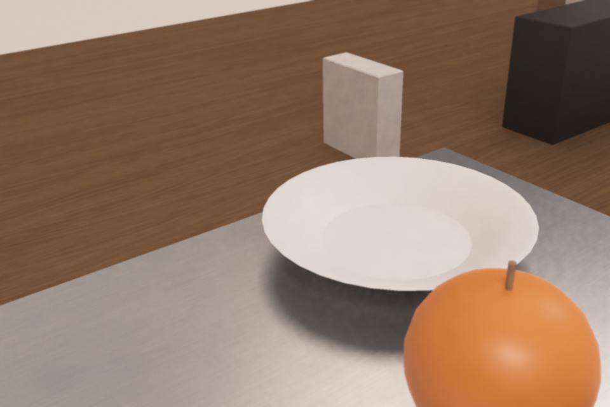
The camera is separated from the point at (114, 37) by 4526 millimetres.
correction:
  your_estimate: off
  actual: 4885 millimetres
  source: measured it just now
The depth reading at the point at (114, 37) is 4885 millimetres.
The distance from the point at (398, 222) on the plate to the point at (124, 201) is 2325 millimetres.
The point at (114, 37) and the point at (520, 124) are 3091 millimetres apart.
